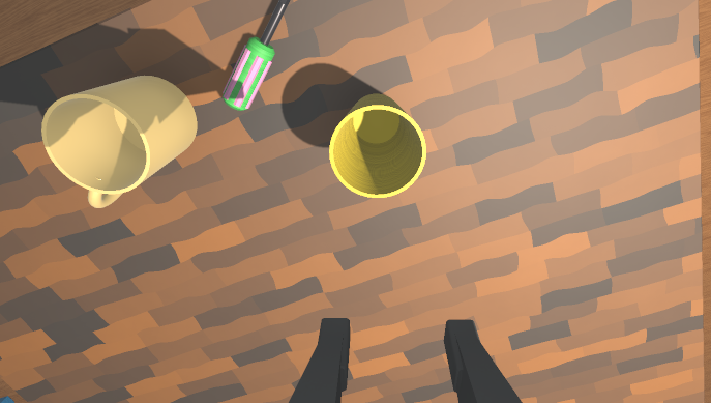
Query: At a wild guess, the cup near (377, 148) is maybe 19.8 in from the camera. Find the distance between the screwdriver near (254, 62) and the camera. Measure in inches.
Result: Approx. 13.7 in
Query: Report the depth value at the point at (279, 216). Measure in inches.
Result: Approx. 17.2 in
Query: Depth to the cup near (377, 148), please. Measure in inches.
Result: Approx. 15.1 in
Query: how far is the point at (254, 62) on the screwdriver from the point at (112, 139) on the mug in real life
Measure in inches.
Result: Approx. 6.2 in
